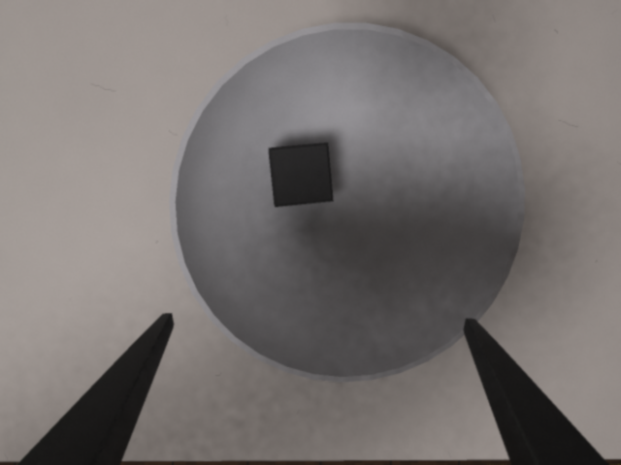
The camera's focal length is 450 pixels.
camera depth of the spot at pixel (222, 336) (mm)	270
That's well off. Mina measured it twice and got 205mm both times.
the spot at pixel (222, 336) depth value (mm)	205
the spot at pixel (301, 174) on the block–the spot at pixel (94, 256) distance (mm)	98
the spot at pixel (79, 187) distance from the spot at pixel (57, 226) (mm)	19
